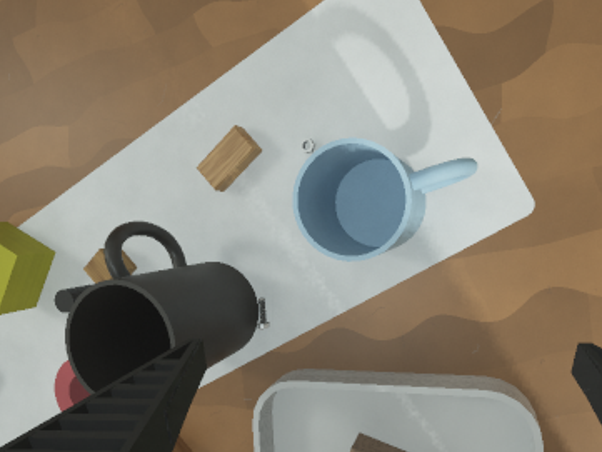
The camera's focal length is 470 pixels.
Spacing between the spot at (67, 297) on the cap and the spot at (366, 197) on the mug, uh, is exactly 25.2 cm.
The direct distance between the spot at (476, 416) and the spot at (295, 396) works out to 13.2 cm.
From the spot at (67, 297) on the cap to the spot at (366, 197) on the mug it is 25.2 cm.
